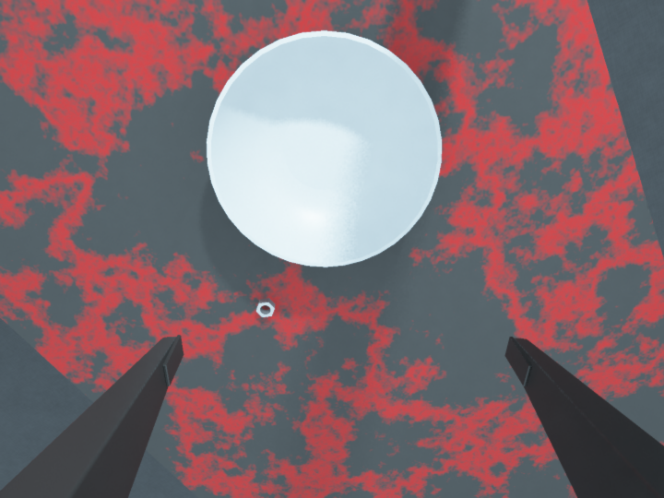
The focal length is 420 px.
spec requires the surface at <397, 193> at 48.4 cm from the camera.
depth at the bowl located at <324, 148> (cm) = 35.9
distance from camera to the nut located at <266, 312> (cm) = 42.3
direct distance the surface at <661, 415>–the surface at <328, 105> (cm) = 52.3
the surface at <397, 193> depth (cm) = 35.6
